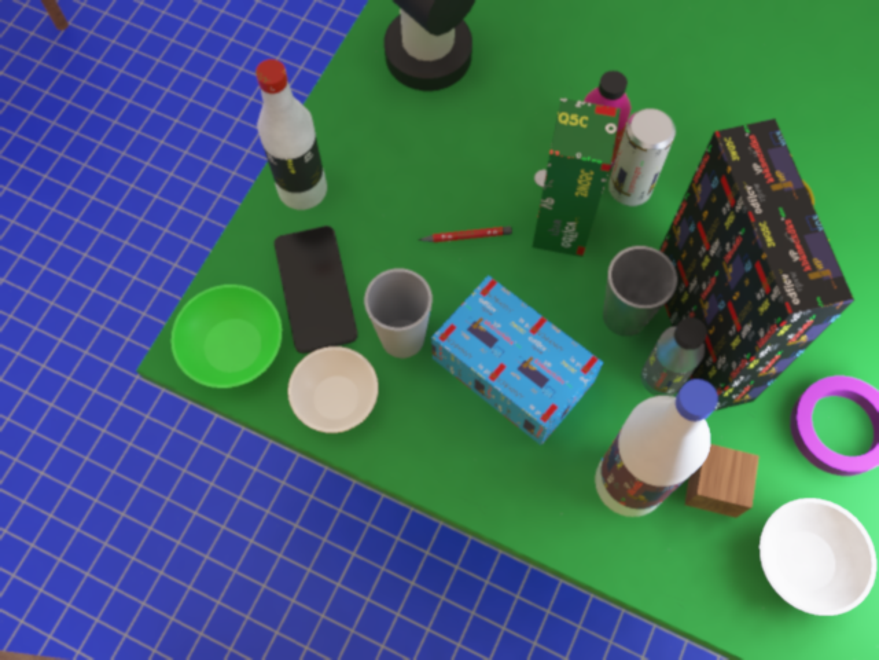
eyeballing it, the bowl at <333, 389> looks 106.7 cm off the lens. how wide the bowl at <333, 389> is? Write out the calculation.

Depth ≈ 105.5 cm
Edges: (294, 370), (372, 409)
Size in the image = √((372 - 294)² + (409 - 370)²) = 87 px
Focal length ≈ 960 px
Physical size = depth · size in the image / focal length = 105.5 · 87 / 960 = 9.6 cm
